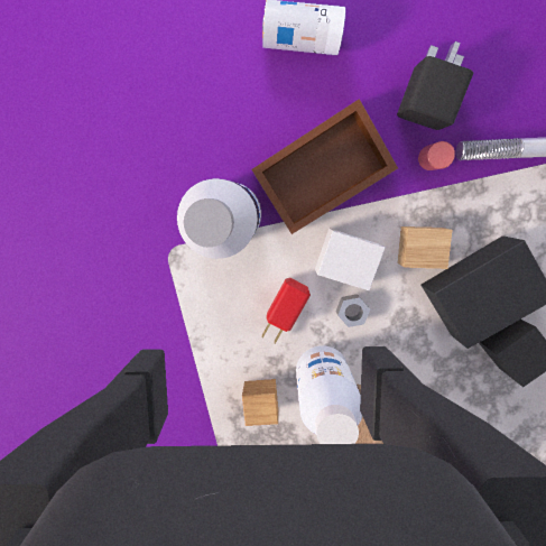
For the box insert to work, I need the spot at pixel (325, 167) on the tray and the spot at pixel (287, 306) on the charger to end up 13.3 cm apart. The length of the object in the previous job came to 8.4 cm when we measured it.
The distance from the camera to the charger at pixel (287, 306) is 35.7 cm.
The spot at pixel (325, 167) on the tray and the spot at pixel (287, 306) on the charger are 12.6 cm apart.
